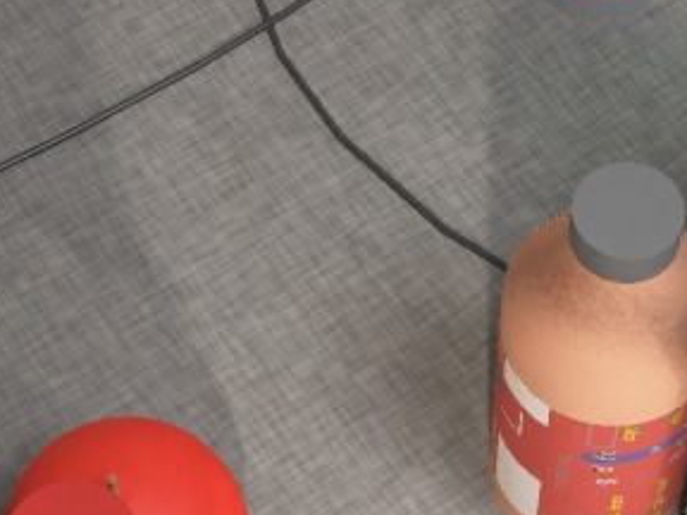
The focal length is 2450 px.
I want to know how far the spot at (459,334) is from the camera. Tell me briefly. About 81.4 cm from the camera.
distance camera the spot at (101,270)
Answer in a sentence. Its depth is about 82.9 cm.
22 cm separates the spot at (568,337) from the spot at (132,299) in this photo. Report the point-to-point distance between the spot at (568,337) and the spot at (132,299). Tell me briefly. Based on your figure, 22 cm.
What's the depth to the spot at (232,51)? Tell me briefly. Depth: 94.7 cm.
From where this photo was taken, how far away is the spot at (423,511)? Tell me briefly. Depth: 85 cm.
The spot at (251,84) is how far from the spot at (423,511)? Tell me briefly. Straight line: 18.9 cm.
